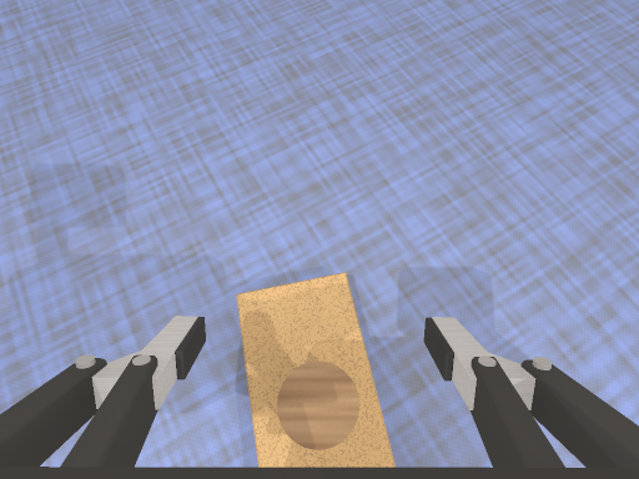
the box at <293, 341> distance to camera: 19.5 centimeters
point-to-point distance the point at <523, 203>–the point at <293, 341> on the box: 16.7 centimeters
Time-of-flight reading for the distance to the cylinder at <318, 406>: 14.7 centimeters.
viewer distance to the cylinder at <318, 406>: 14.7 centimeters
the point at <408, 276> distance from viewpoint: 23 centimeters
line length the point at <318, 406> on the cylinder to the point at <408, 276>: 10.6 centimeters
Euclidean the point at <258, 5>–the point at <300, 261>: 23.2 centimeters
